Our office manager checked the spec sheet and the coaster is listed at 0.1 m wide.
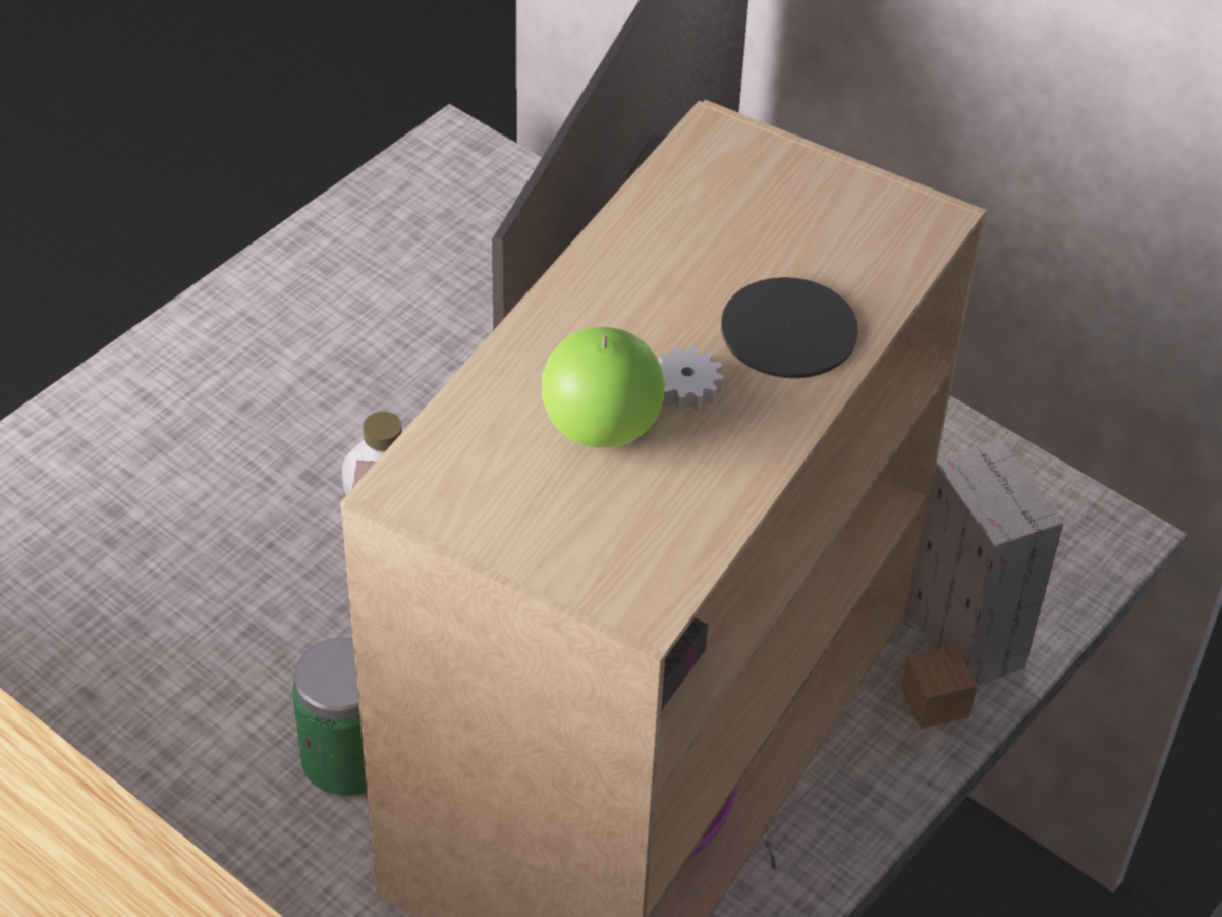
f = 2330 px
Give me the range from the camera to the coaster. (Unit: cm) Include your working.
Real span: about 10.0 cm (your figure)
Opposite edges: (721, 328), (857, 328)
Apparent span = 857 - 721 = 136 px
Depth = focal length * real span / apparent span = 2330 * 10.0 / 136 = 171.3 cm
